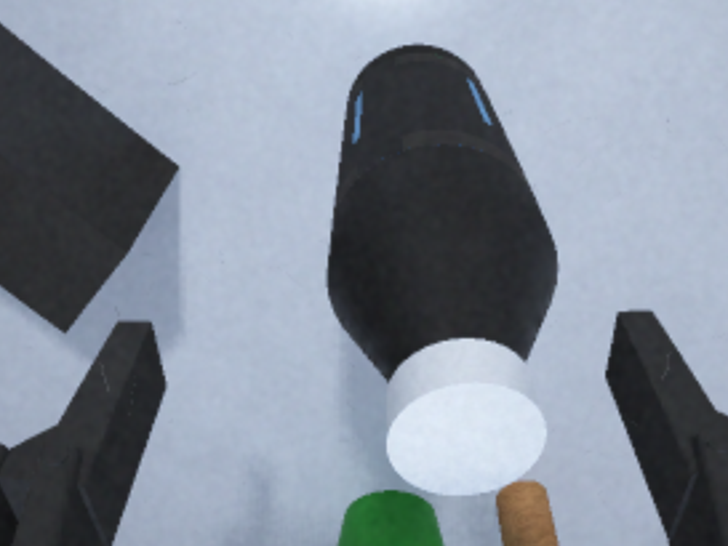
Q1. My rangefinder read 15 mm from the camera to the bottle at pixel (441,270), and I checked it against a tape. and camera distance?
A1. Roughly 14.9 cm. The 15 mm figure must have the wrong number or unit.

